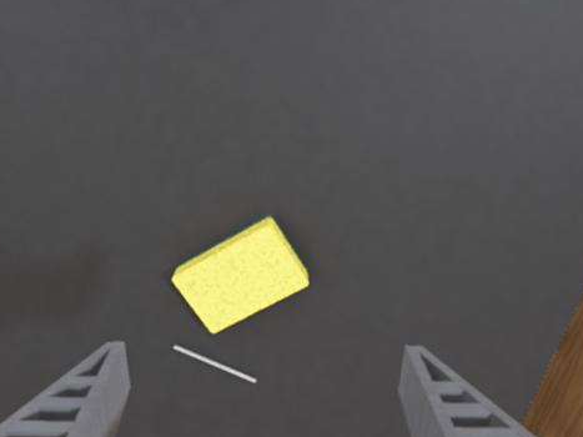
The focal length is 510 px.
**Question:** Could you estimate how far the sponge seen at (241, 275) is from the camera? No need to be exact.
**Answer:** Approximately 42 cm.

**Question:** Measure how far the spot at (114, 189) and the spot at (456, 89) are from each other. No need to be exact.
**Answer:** Approximately 28 cm.

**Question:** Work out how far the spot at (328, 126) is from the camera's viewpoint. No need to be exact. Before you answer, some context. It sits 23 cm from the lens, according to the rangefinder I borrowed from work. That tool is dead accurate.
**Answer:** 23 cm.

